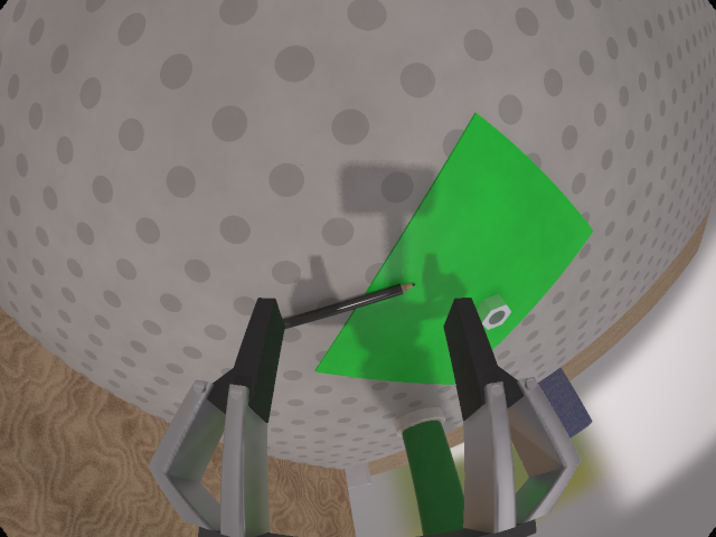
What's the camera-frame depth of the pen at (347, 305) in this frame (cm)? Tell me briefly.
22.2 cm from the camera.
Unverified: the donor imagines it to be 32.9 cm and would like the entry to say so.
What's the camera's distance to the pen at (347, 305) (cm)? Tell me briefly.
Somewhere near 22.2 cm.
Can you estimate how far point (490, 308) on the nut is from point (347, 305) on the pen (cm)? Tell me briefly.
14.2 cm
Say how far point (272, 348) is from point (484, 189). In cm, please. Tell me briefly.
Roughly 17.9 cm.
